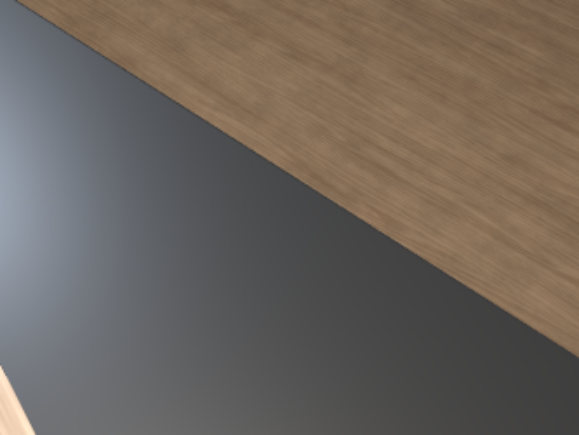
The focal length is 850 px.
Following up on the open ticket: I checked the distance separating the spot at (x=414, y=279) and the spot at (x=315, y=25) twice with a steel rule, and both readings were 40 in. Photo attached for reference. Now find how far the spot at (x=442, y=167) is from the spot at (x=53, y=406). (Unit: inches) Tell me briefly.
The 3D distance between the spot at (x=53, y=406) and the spot at (x=442, y=167) comes to 34.8 in.

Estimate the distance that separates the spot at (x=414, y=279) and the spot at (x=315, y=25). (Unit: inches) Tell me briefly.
Measured point to point, the spot at (x=414, y=279) and the spot at (x=315, y=25) are 40 in apart.

